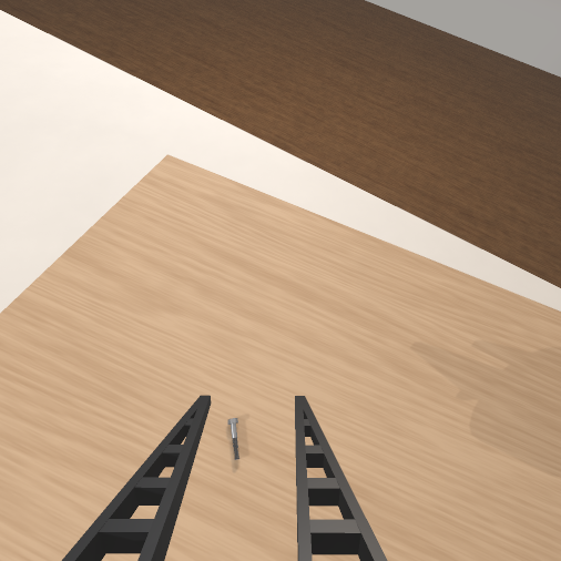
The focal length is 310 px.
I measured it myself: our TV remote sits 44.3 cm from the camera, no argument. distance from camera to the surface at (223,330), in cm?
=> 26.1
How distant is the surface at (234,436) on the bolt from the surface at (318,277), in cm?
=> 15.4
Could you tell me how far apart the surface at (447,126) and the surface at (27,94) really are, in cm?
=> 263.6
